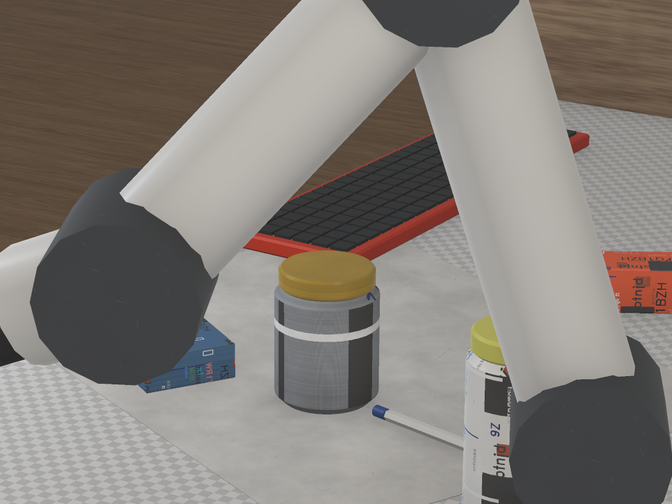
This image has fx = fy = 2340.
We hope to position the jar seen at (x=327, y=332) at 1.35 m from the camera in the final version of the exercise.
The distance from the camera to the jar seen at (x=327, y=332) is 1.65 m.
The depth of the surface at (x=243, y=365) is 1.77 m.
